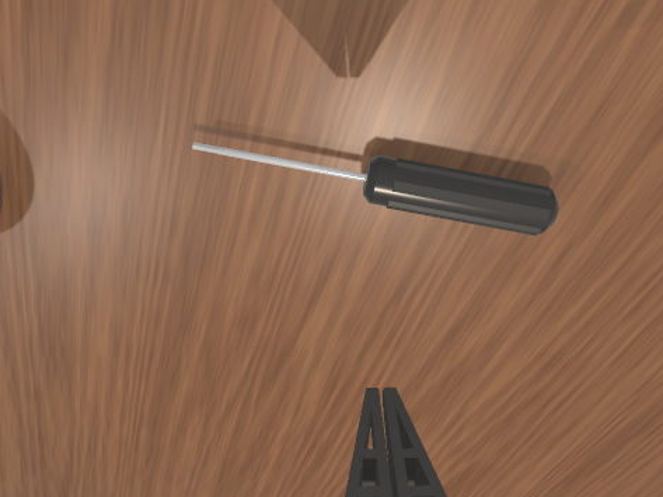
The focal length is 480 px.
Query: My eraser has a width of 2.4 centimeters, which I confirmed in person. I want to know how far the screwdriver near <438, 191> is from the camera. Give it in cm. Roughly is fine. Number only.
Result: 19
